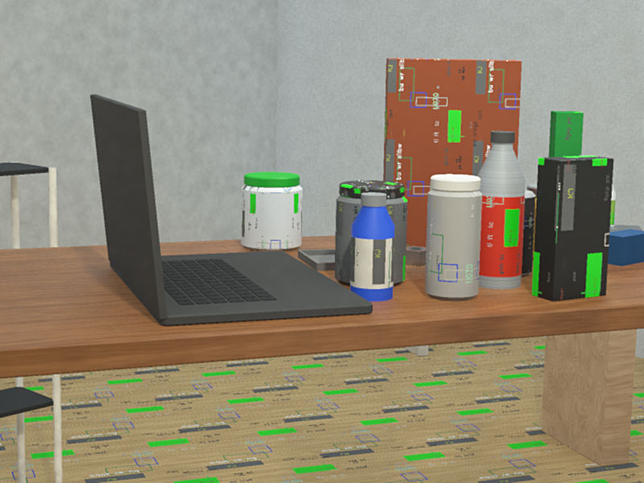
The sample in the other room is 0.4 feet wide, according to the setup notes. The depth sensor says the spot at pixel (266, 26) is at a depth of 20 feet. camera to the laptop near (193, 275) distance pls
~4.9 feet
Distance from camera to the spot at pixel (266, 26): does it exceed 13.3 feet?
yep
